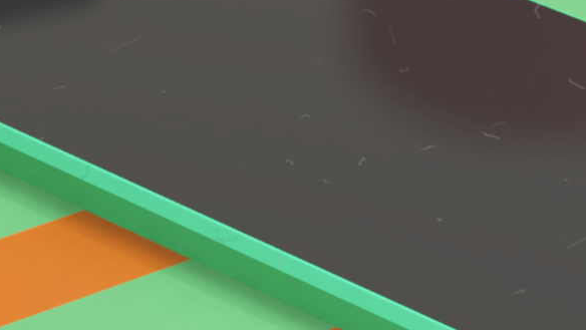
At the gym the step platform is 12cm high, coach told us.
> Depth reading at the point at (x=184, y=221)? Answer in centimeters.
42
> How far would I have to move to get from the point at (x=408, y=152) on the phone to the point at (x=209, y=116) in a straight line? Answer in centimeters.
3
